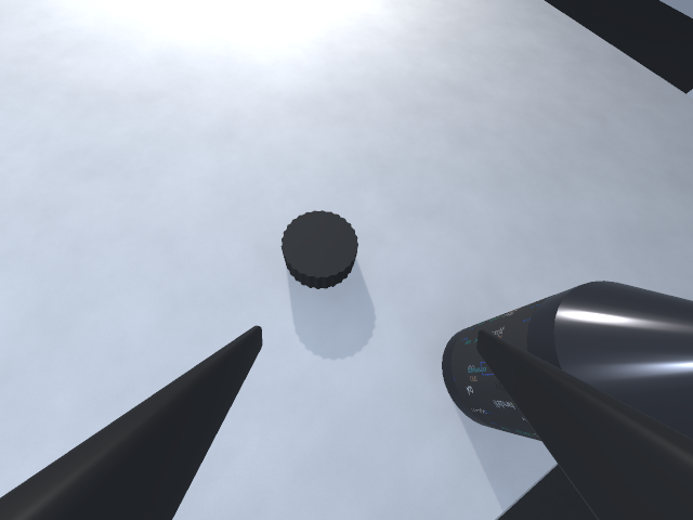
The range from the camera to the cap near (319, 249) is 7 inches.
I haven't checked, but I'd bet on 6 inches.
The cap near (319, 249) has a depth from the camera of 7 inches.
